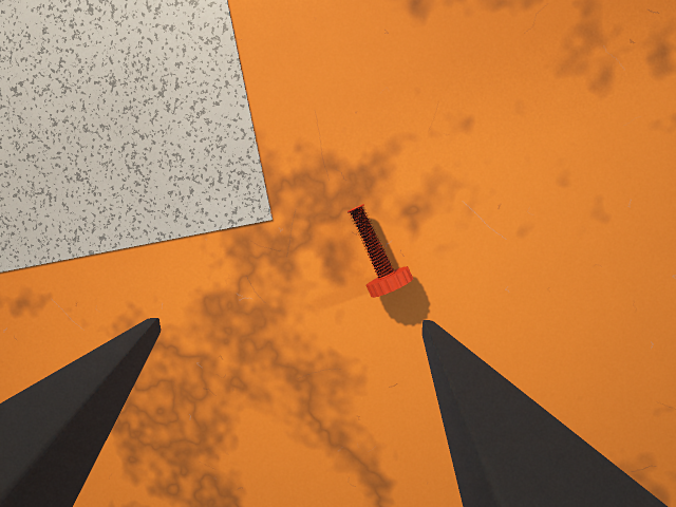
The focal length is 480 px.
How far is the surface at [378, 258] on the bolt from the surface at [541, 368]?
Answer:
The distance is about 83mm.
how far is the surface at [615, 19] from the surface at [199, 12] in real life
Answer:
The distance is about 168mm.
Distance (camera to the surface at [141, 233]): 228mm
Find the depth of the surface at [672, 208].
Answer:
Depth: 182mm.
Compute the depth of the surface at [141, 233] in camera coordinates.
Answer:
That's 228mm.
